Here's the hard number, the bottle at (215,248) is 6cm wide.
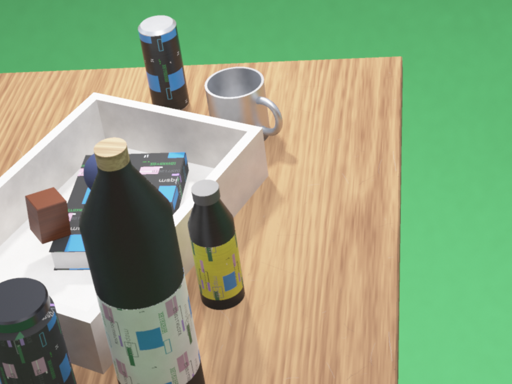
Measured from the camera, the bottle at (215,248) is 155cm away.
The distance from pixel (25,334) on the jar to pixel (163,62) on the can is 70cm.
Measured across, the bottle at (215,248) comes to 6cm.
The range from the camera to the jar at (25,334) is 140cm.
